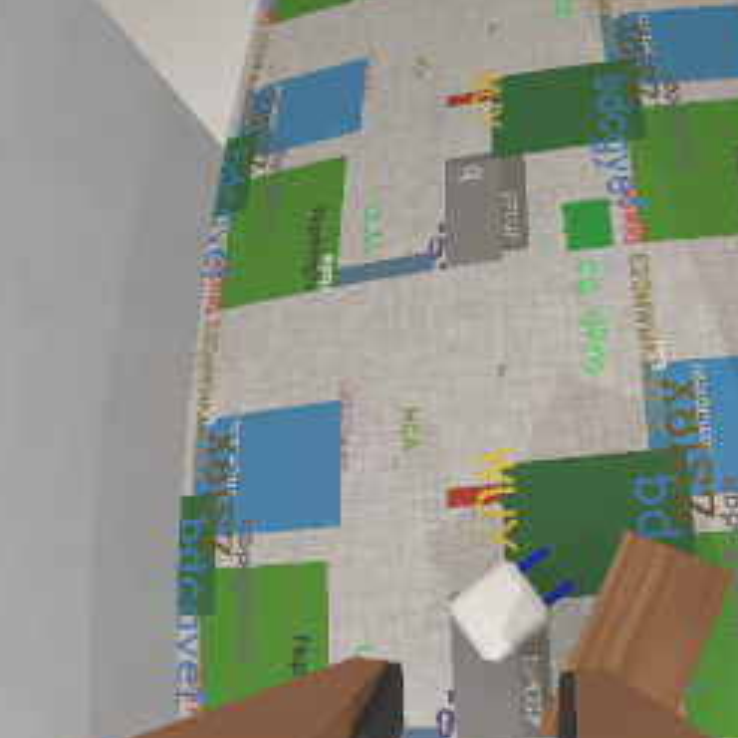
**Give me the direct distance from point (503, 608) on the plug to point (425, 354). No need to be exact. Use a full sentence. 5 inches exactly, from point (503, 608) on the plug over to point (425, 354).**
The 3D distance between point (503, 608) on the plug and point (425, 354) comes to 5 inches.

